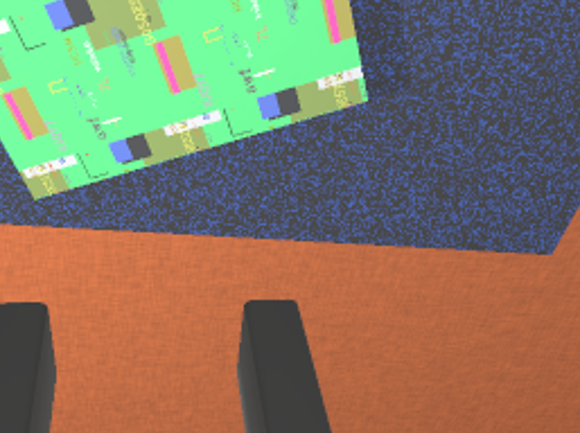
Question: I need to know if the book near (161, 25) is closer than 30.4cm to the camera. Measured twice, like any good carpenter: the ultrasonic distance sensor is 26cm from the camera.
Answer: No

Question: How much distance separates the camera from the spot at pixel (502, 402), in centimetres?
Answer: 186cm

